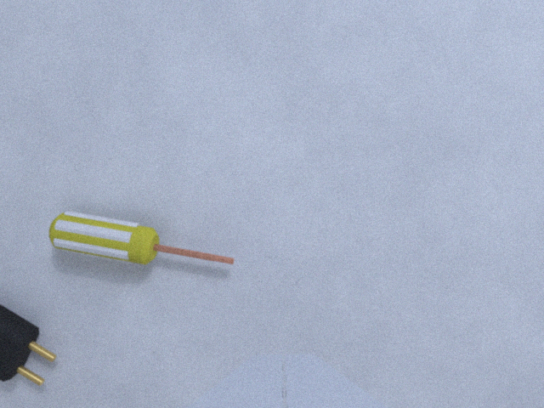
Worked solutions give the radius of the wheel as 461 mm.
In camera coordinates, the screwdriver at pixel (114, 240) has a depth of 236 mm.
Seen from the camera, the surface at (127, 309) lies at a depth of 267 mm.
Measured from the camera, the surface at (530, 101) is 212 mm away.
